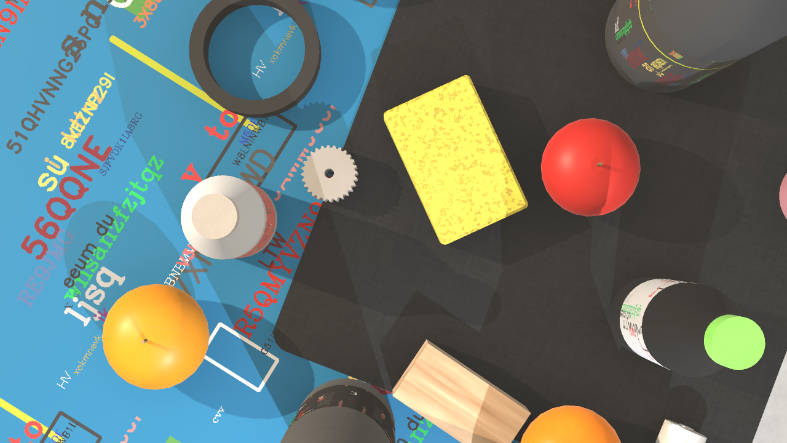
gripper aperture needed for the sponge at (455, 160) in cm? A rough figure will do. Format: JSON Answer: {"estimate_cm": 7}
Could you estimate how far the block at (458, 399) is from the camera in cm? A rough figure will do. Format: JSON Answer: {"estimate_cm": 85}
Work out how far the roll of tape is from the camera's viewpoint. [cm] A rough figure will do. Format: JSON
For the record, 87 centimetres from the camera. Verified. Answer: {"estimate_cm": 87}
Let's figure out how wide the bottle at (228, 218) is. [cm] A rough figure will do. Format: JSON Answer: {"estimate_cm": 6}
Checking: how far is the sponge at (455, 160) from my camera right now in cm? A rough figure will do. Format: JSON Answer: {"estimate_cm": 86}
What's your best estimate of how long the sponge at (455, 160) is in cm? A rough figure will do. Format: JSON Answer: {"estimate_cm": 11}
